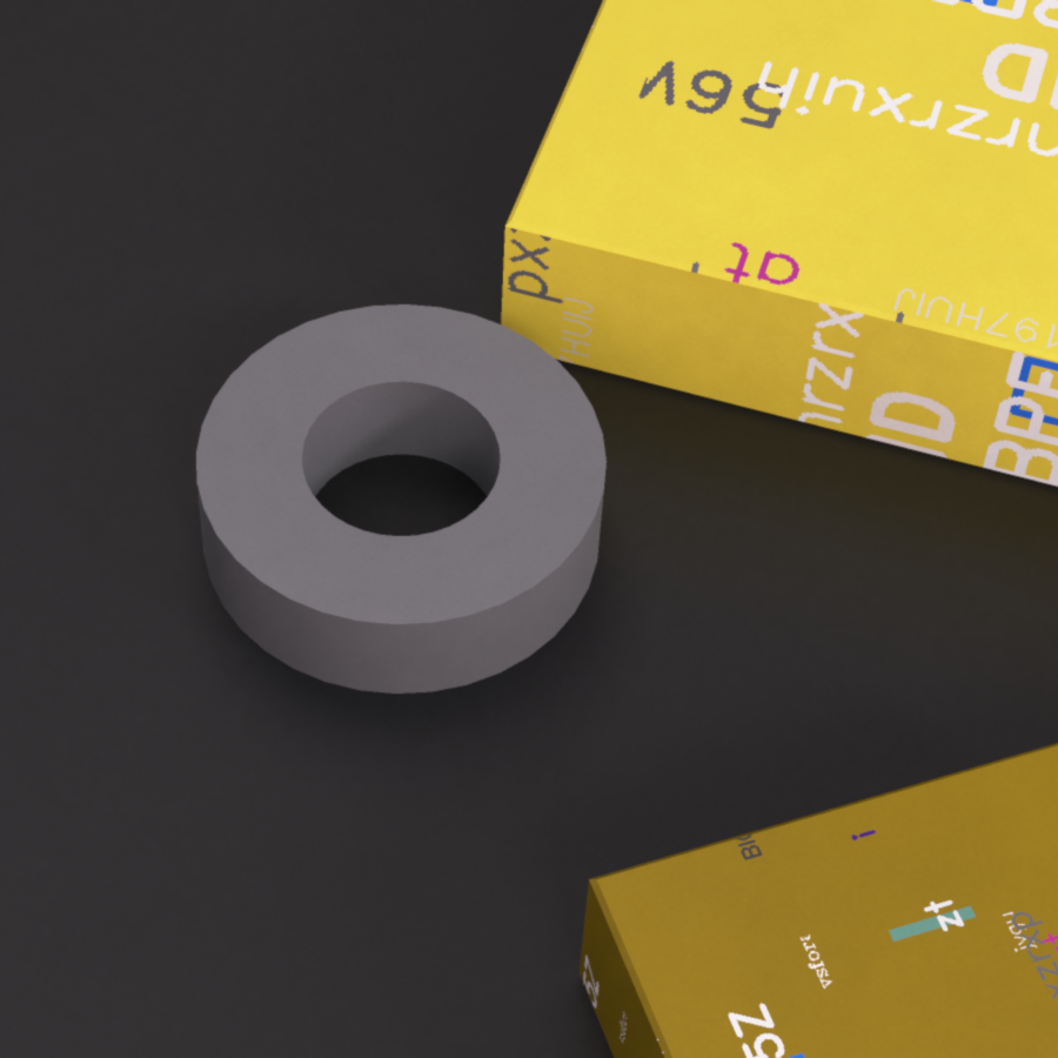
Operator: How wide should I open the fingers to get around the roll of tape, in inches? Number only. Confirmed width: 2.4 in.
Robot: 2.4
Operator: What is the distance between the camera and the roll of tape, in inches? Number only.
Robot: 16.2
